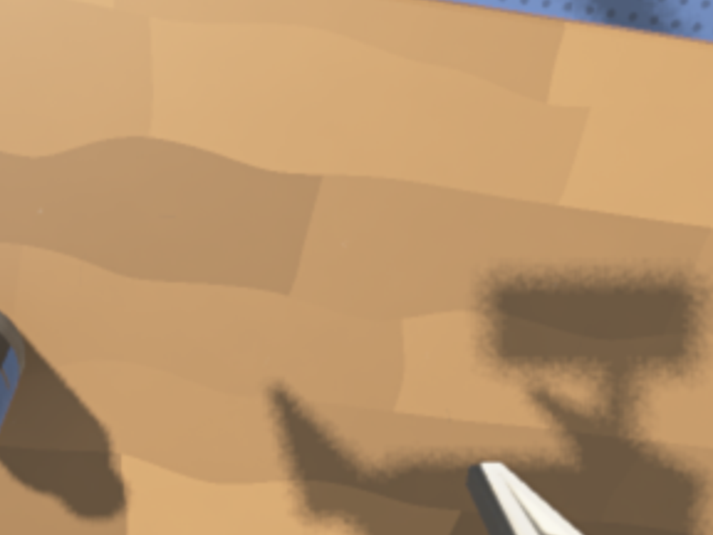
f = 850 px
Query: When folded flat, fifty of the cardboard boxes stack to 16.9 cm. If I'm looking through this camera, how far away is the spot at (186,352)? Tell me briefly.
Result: Seen from the camera, the spot at (186,352) lies at a depth of 35.8 cm.
